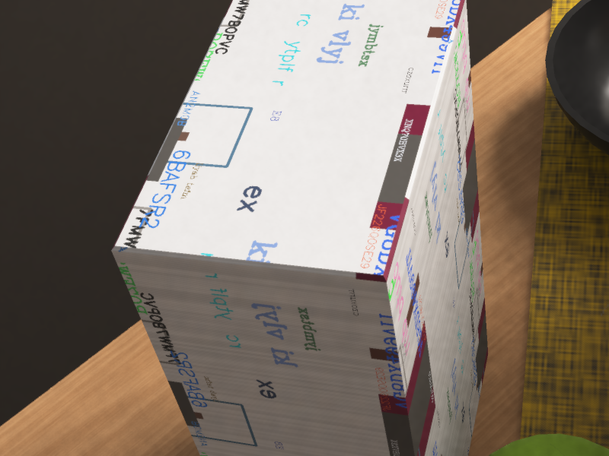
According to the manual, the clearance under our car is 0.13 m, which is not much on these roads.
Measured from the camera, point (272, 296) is 0.247 m away.
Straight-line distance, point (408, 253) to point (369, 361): 0.026 m.
